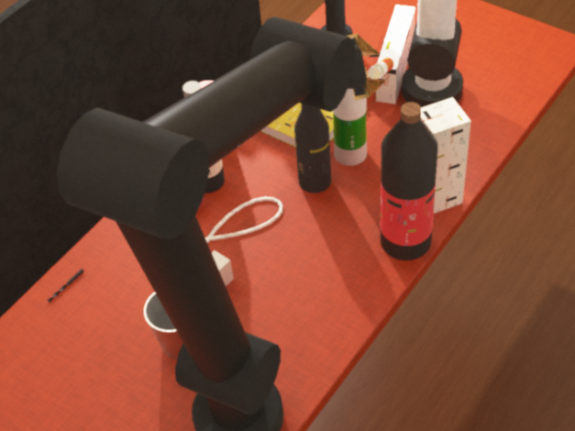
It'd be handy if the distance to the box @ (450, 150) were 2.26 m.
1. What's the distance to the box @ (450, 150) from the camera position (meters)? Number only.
1.71
